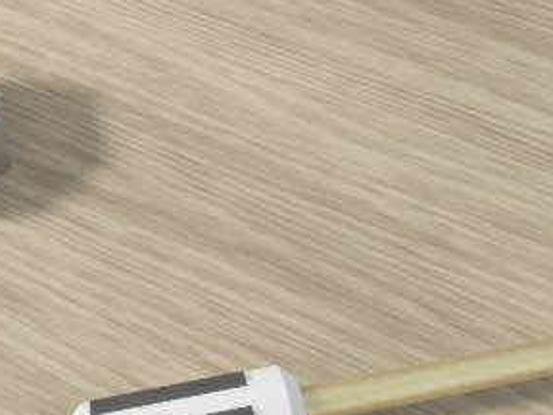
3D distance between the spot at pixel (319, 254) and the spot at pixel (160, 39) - 7.9 cm
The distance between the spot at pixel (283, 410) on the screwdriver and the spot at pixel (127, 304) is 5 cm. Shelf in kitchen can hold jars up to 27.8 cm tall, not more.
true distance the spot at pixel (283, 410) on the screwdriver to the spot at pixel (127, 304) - 5 cm
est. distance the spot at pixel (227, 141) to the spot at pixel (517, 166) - 7.3 cm
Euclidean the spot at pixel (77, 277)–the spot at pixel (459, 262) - 9 cm
